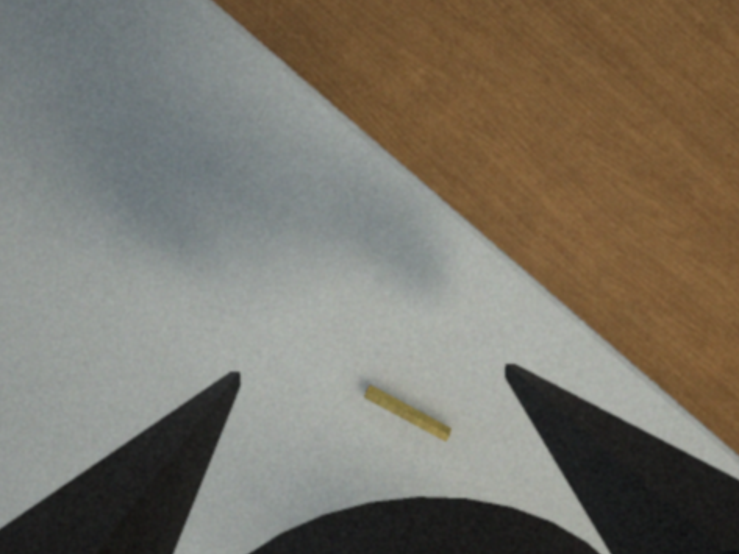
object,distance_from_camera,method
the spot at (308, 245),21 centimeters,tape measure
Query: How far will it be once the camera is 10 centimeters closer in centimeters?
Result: 11 centimeters.
